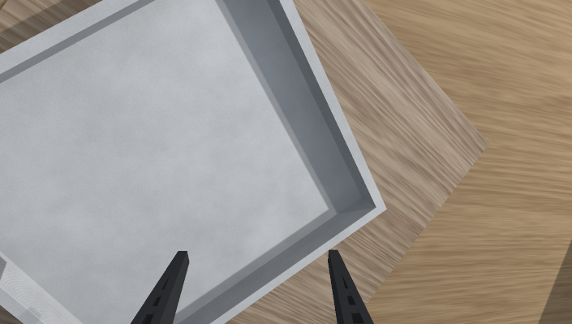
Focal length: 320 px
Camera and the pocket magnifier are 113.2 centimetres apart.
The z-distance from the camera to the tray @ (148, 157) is 21.5 centimetres.
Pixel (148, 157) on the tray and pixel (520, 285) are 45.9 centimetres apart.
